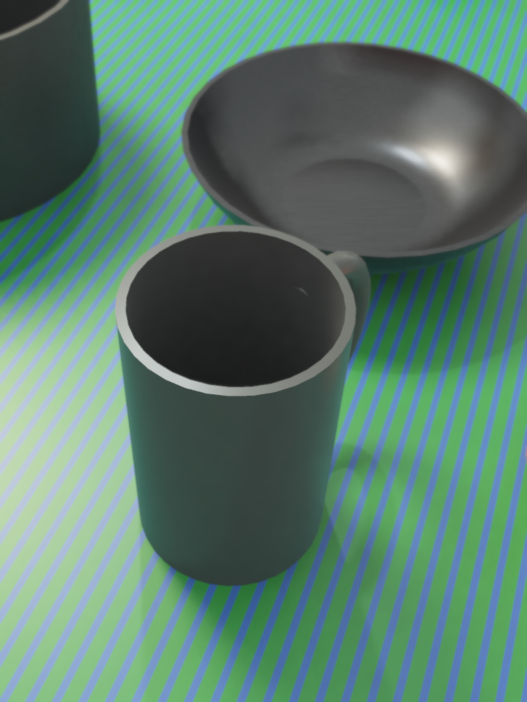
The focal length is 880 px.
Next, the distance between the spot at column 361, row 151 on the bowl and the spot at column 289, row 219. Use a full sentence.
In the real scene, the spot at column 361, row 151 on the bowl and the spot at column 289, row 219 are separated by 7.3 cm, point to point.

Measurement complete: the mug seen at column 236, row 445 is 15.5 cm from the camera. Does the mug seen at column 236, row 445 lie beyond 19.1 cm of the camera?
No

